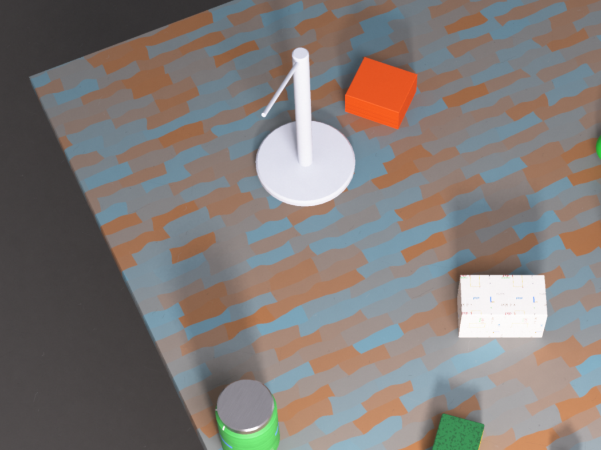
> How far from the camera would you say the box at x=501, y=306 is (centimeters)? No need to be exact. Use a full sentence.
Measured from the camera, the box at x=501, y=306 is 216 centimetres away.
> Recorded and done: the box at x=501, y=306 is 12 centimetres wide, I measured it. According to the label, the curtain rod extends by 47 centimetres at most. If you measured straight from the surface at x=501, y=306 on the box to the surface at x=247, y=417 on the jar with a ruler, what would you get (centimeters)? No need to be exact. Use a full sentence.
The 3D distance between the surface at x=501, y=306 on the box and the surface at x=247, y=417 on the jar comes to 38 centimetres.
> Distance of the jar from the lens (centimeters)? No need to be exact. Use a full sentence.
The range from the camera to the jar is 184 centimetres.
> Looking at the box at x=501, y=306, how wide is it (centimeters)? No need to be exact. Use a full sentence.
The box at x=501, y=306 measures 12 centimetres across.
